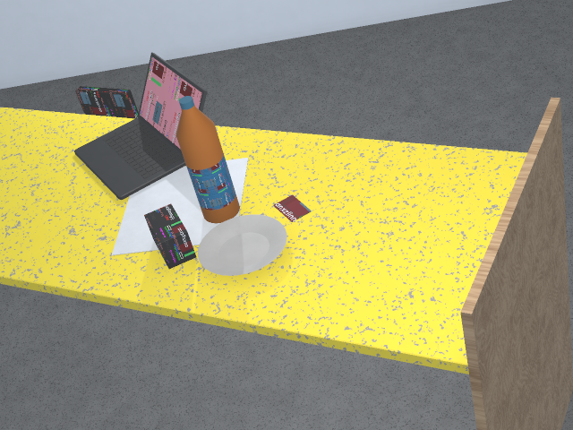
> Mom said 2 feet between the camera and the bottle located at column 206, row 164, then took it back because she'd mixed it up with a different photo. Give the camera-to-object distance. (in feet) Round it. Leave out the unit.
7
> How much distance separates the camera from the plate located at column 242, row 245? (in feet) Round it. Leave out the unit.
7
